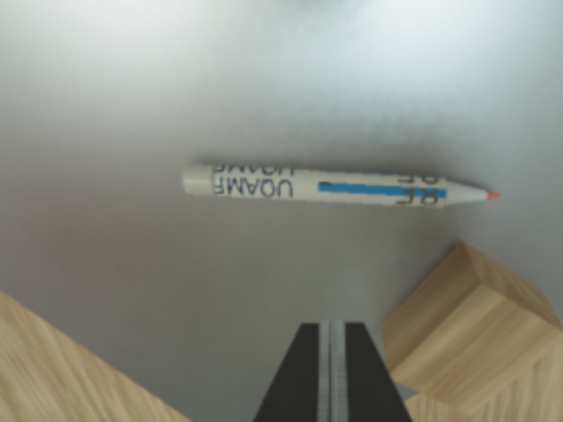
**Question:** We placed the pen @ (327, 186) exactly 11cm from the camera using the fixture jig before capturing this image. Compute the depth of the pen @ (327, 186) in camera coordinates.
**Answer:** 11cm

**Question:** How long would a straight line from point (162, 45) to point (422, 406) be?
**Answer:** 13.7cm

